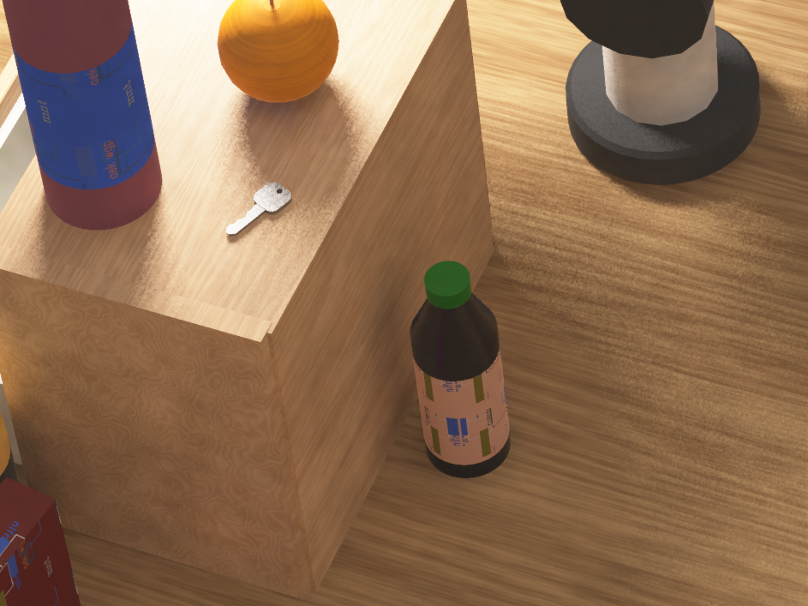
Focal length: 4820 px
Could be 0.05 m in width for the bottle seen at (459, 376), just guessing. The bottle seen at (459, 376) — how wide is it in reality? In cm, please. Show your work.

Distance ~ 318.9 cm
Edges: (415, 374), (501, 363)
Apparent size = sqrt((501 - 415)**2 + (374 - 363)**2) = 87 px
Real size = distance * apparent size / focal length = 318.9 * 87 / 4820 = 5.8 cm
